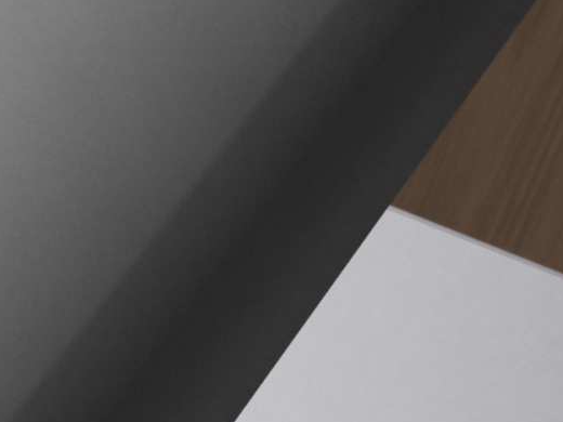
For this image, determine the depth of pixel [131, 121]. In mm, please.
roughly 357 mm
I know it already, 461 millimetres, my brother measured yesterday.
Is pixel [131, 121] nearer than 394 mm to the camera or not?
nope
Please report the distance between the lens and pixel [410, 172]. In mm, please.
roughly 521 mm
